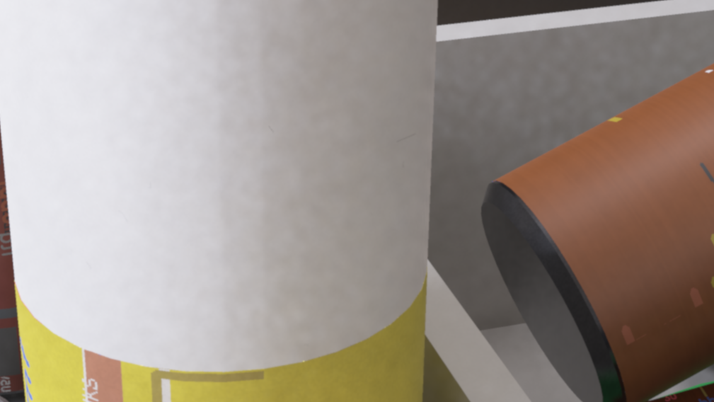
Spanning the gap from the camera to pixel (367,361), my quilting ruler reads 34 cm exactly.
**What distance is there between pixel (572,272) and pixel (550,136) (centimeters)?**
16.3 cm

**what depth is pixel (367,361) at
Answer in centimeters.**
That's 34 cm.

